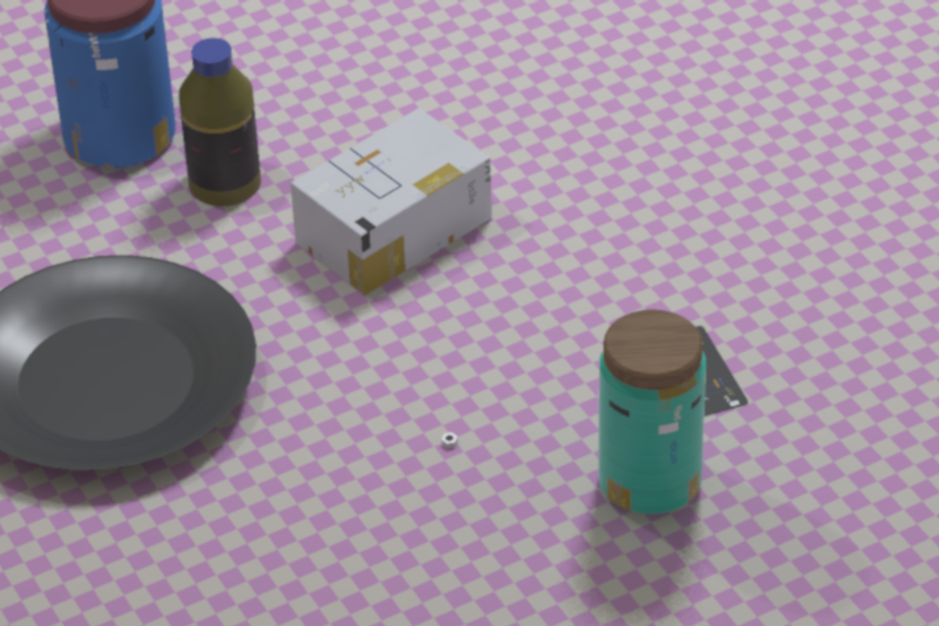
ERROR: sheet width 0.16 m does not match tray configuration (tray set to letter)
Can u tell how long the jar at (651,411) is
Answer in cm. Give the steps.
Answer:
Distance ≈ 211.1 cm
Edge pixels: (650, 513), (653, 310)
Apparent size = √((653 − 650)² + (513 − 310)²) = 203 px
Focal length ≈ 3150 px
Physical size = distance × apparent size / focal length = 211.1 × 203 / 3150 = 13.6 cm
